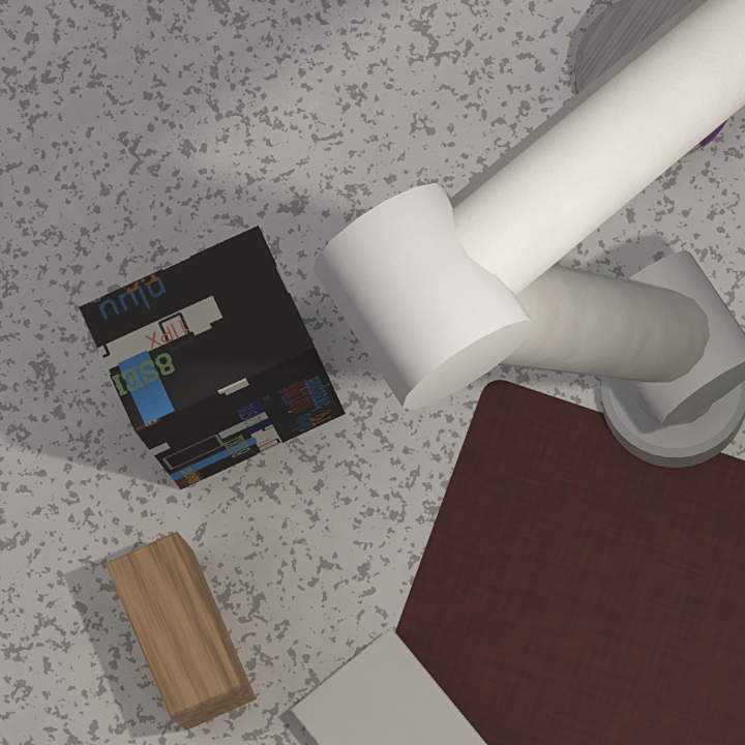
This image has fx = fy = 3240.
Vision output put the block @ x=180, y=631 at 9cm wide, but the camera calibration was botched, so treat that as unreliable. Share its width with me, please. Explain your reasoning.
Depth: about 160.3 cm
Edges: (141, 647), (219, 614)
Size in pixels = sqrt((219 - 141)^2 + (647 - 614)^2) = 85 px
Real size = depth * size in pixels / focal length = 160.3 * 85 / 3240 = 4.2 cm
